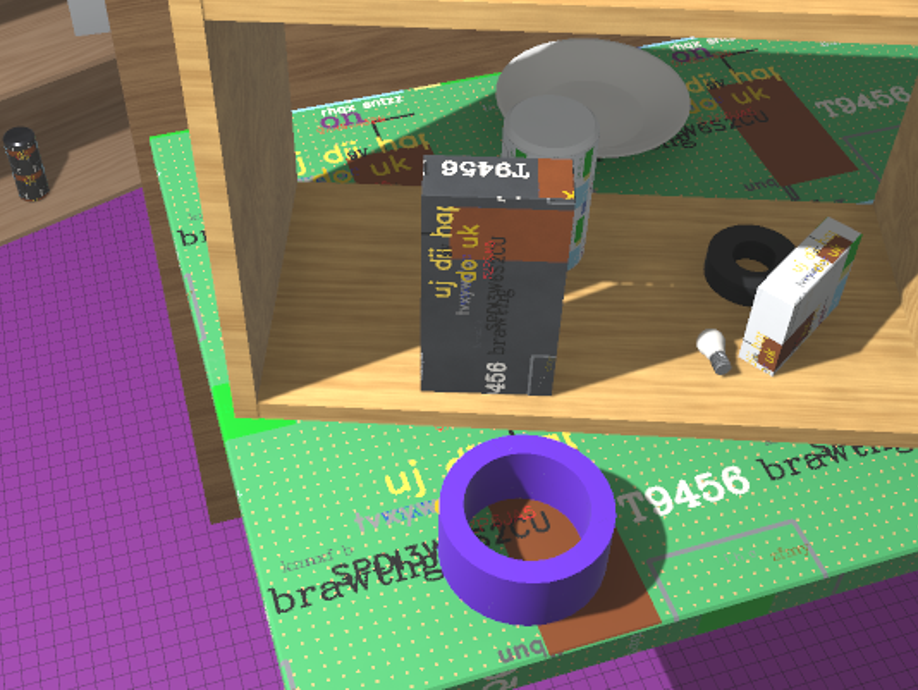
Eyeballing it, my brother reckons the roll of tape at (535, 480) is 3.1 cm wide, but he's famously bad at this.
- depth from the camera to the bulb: 86 cm
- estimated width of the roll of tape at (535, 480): 10.1 cm
